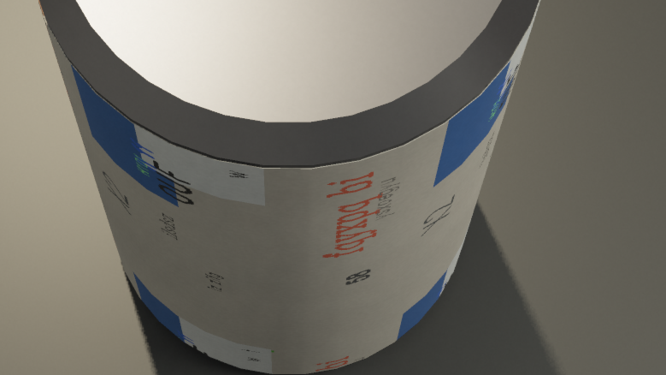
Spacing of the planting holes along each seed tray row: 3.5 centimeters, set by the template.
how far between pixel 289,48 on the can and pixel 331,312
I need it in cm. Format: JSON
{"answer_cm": 7.7}
